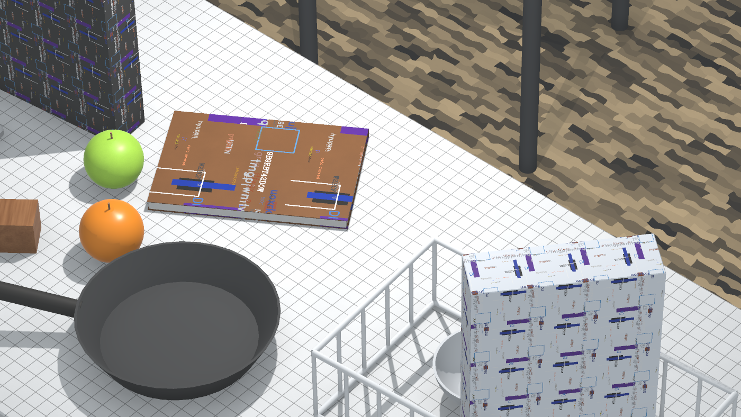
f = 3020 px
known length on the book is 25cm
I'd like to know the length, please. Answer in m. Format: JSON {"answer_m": 0.25}
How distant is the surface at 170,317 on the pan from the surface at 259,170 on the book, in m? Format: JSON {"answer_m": 0.26}
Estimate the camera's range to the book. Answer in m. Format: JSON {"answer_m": 3.73}
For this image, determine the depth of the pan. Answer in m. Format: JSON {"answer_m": 3.56}
